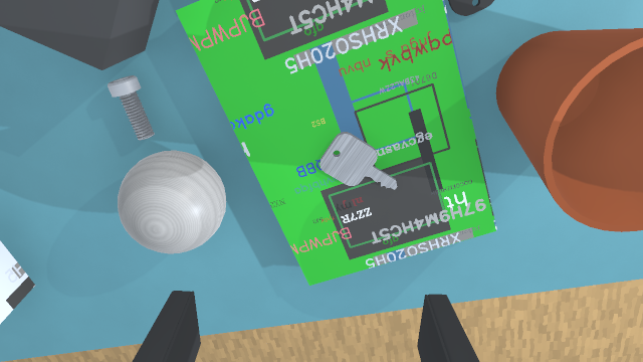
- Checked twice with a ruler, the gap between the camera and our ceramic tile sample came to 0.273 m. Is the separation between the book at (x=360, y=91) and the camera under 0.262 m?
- yep
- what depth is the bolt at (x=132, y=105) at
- 0.234 m
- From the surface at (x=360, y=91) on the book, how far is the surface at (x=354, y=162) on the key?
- 0.039 m
